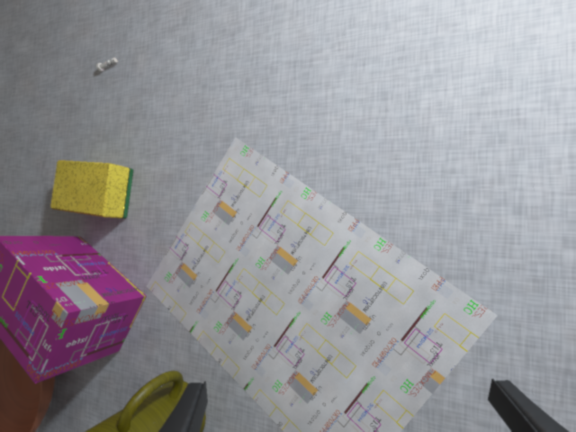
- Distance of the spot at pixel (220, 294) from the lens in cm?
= 34.4
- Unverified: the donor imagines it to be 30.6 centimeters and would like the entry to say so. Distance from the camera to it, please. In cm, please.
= 34.4
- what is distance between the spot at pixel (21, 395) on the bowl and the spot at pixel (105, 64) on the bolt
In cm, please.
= 48.1
